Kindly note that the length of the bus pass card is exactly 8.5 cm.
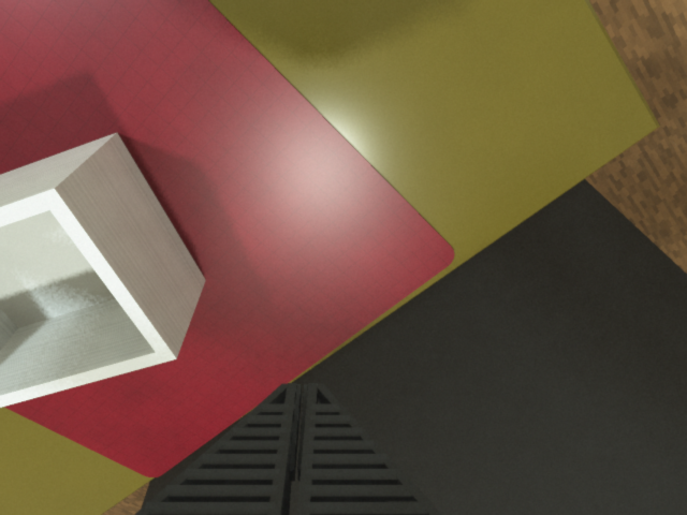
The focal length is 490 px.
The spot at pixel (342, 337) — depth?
33.1 cm
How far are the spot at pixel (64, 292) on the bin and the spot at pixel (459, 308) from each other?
62.6 cm
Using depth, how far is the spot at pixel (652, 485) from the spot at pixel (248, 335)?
40.8 cm
